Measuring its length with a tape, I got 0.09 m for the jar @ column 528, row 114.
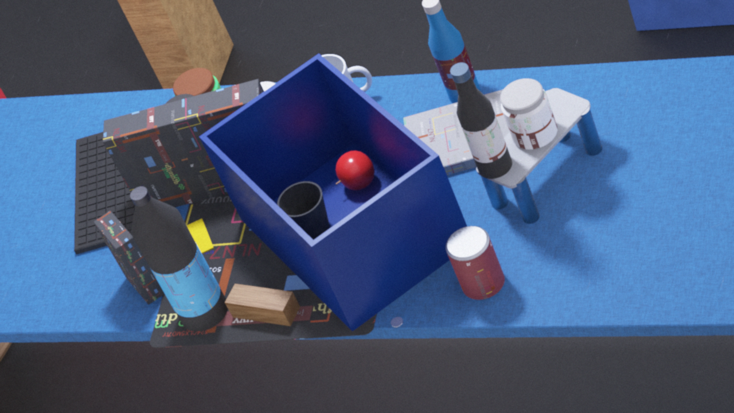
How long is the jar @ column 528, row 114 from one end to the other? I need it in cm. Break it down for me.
Actual size ~ 9.0 cm (your figure)
Answer: 9.0 cm
